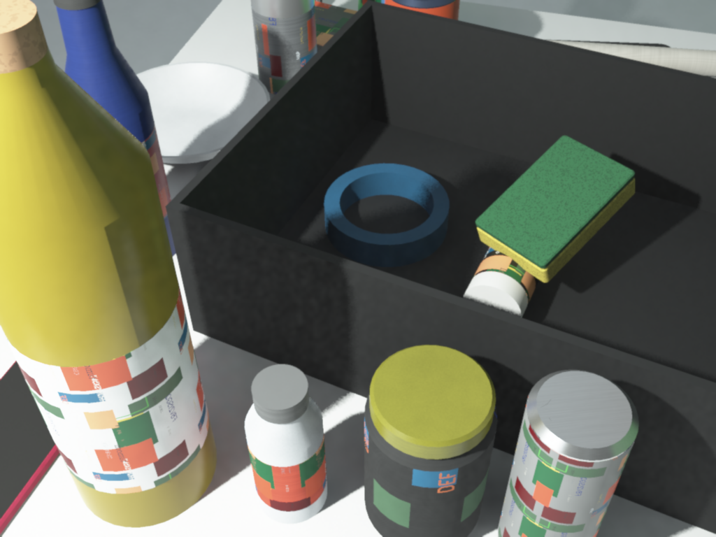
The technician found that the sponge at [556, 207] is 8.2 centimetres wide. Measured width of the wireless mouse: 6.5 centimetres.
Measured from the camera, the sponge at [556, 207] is 71.3 centimetres away.
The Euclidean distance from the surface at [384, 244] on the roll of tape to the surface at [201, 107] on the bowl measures 33.9 centimetres.
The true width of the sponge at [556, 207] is 8.2 centimetres.
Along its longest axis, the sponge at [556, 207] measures 12.3 centimetres.
